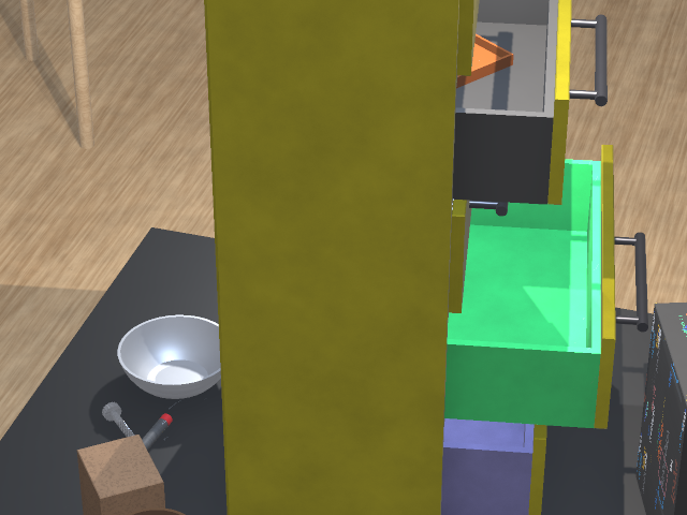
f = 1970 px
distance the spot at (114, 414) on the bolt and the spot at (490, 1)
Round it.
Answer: 57 cm.
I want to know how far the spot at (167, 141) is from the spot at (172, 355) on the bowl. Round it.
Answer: 166 cm.
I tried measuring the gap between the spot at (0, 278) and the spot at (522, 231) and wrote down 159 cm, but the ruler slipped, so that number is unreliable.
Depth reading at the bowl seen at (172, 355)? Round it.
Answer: 213 cm.
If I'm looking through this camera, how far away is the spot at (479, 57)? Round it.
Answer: 190 cm.
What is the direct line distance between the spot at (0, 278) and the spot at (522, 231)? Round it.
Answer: 149 cm.
